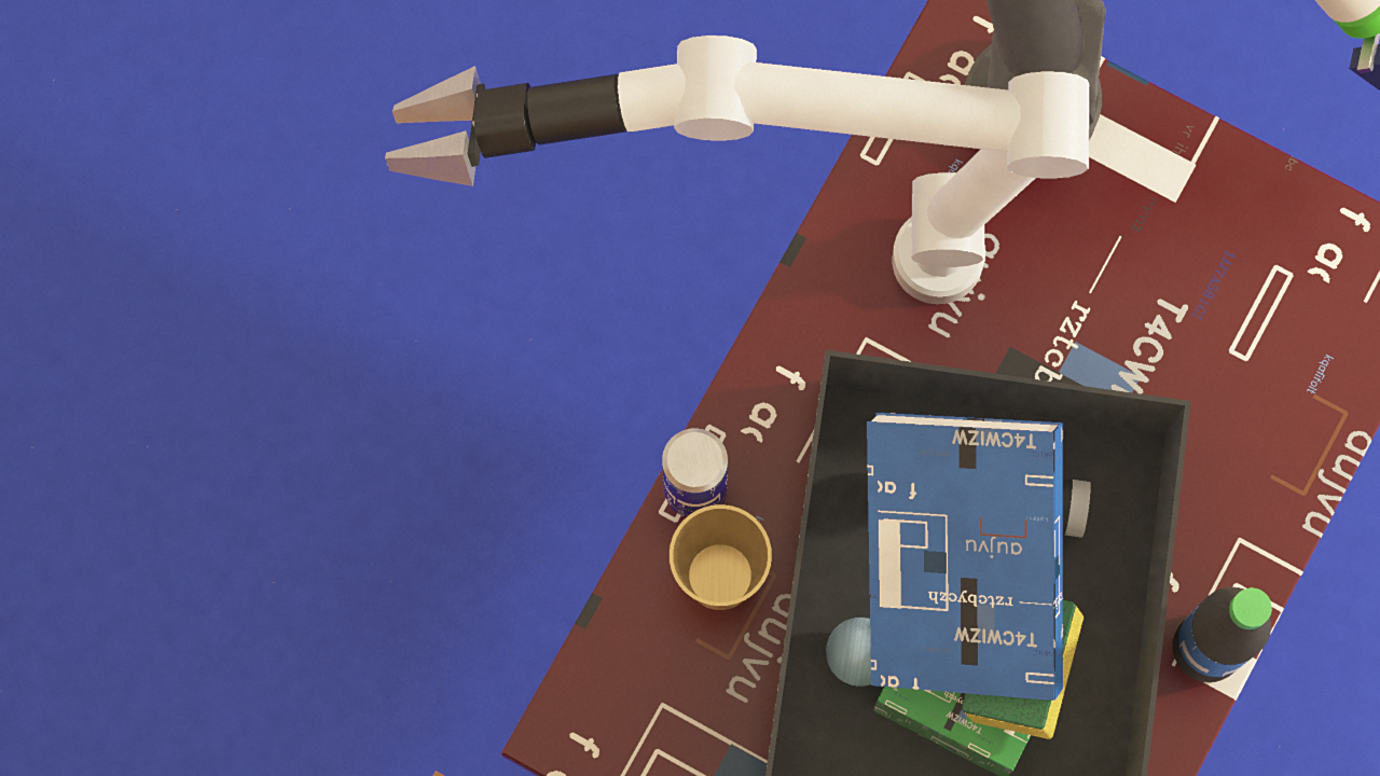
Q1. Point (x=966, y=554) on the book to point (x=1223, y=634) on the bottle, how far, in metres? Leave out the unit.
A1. 0.21

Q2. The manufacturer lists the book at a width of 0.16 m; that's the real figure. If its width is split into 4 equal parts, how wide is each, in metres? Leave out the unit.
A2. 0.04

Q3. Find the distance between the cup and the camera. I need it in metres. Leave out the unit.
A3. 2.85

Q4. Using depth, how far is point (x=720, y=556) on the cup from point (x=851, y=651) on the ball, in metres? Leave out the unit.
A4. 0.15

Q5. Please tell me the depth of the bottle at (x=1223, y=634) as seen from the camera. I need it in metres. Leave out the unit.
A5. 2.67

